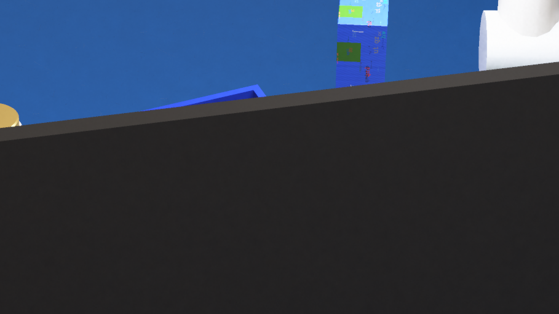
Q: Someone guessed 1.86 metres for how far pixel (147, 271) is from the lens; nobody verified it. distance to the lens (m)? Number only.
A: 1.67
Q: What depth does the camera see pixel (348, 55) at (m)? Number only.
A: 2.37
